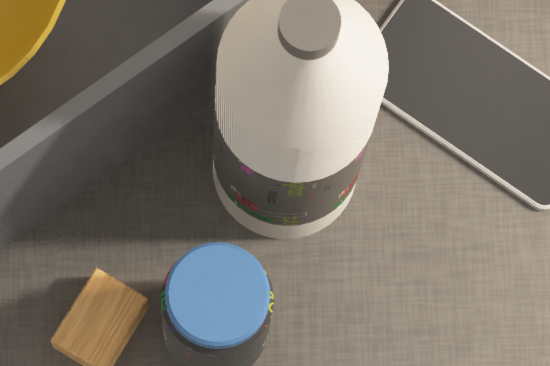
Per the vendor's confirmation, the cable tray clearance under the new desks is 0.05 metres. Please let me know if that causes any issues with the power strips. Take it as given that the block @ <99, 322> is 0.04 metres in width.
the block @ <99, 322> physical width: 0.04 metres
